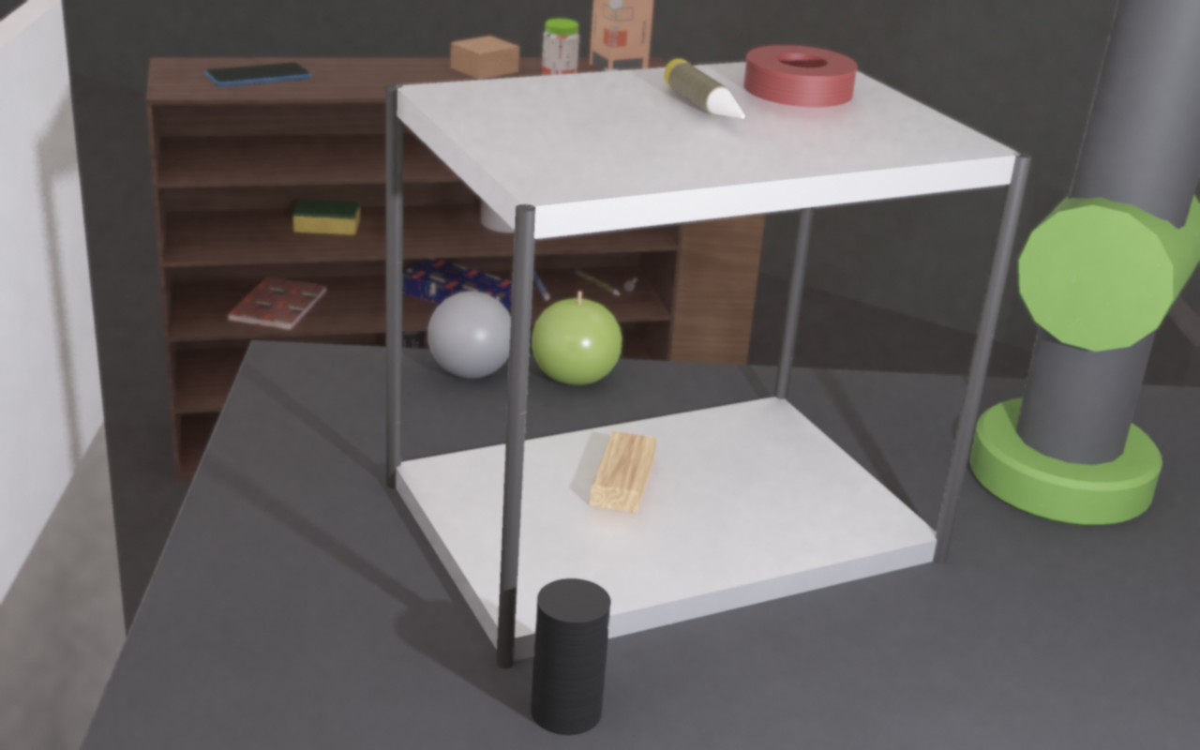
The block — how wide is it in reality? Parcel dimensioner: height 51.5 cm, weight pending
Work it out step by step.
Distance ≈ 98.1 cm
Edges: (600, 464), (646, 479)
Size in pixels = √((646 - 600)² + (479 - 464)²) = 48 px
Focal length ≈ 1490 px
Real size = distance × size in pixels / focal length = 98.1 × 48 / 1490 = 3.2 cm
